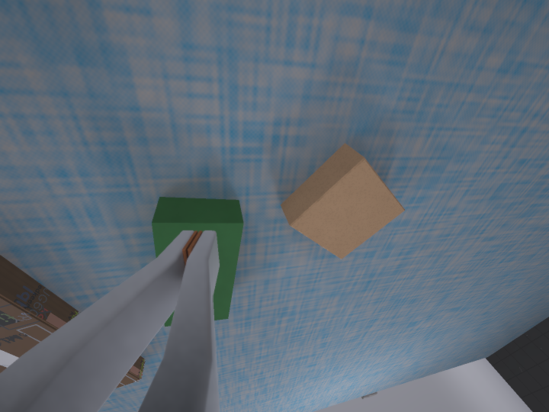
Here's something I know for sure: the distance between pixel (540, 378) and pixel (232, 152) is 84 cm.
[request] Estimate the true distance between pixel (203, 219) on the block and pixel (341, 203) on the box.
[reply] 7 cm
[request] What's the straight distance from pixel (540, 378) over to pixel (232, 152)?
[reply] 84 cm
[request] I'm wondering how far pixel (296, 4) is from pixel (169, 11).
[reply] 4 cm
